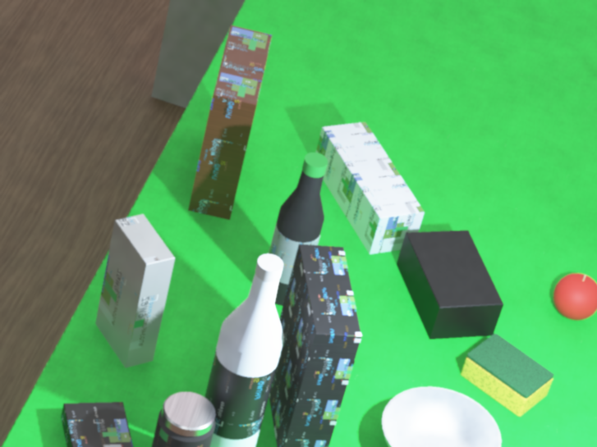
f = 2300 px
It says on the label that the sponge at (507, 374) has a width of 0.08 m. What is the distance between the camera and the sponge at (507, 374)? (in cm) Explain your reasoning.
Physical size ≈ 8.0 cm (given)
Endpoints: (491, 396), (522, 351)
Apparent size = √((522 - 491)² + (396 - 351)²) = 55 px
Depth = focal length · physical size / apparent size = 2300 · 8.0 / 55 = 334.5 cm
